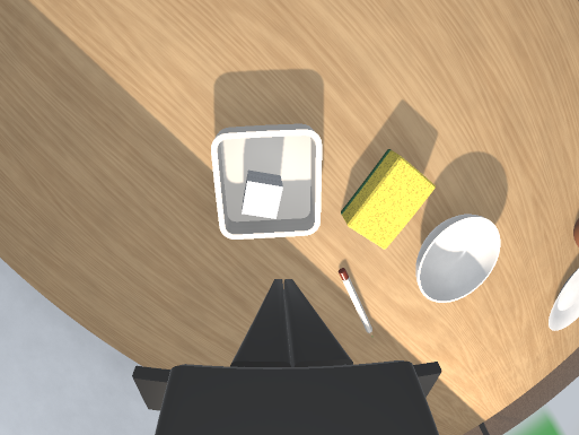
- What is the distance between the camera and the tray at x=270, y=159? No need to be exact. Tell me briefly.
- Depth: 0.32 m.
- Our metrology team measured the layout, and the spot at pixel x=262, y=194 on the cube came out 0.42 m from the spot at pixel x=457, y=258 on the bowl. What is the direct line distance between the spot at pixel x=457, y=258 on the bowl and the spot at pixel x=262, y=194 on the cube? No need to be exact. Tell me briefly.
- It comes to 0.42 m.
